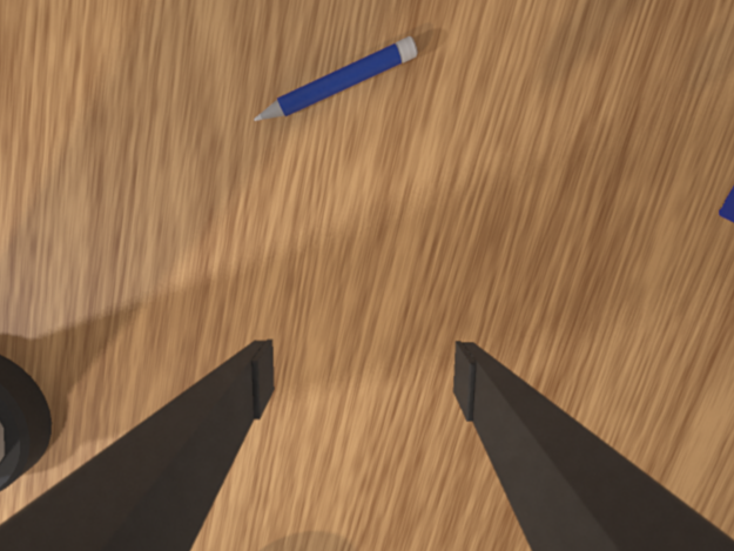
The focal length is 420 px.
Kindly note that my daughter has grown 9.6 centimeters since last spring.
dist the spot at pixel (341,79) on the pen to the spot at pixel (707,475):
32.2 centimeters
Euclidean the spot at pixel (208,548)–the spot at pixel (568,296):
27.8 centimeters
